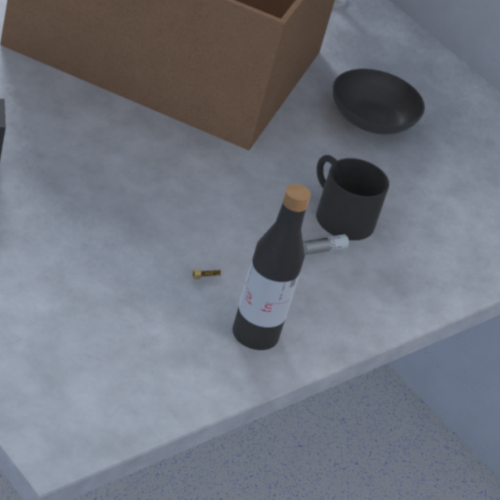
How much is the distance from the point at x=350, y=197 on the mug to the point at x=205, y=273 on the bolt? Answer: 0.23 m
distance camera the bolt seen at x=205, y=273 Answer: 2.31 m
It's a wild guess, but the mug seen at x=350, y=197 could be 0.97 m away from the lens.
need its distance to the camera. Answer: 2.39 m
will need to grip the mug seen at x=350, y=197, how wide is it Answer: 0.08 m
